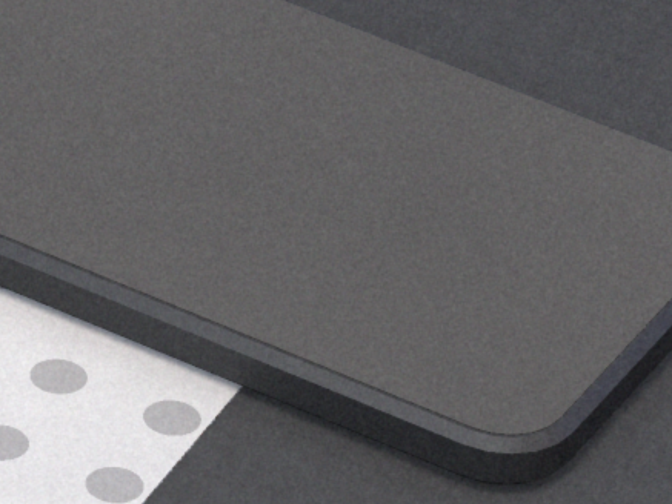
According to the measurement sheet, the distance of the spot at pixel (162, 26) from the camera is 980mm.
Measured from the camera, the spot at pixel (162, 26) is 980mm away.
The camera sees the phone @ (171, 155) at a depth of 957mm.
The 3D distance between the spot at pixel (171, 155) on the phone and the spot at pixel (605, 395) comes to 69mm.
